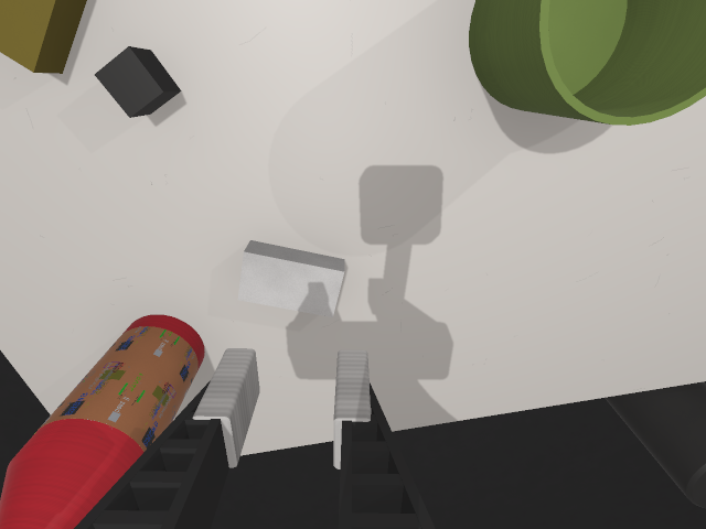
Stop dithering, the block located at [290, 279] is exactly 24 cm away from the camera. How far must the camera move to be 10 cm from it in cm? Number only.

14

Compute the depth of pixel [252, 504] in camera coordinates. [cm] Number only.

153.6

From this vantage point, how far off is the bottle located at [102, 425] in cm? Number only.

18.8

